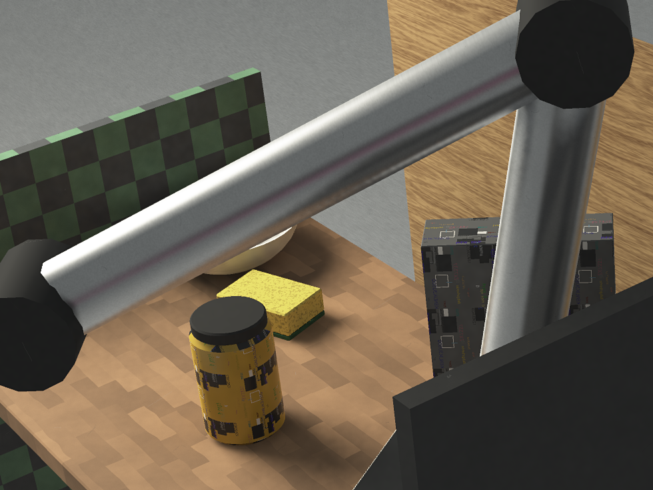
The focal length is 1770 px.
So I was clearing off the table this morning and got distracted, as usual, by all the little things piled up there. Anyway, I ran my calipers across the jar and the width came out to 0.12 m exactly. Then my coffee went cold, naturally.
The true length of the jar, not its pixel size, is 0.22 m.
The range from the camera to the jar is 2.55 m.
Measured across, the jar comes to 0.12 m.
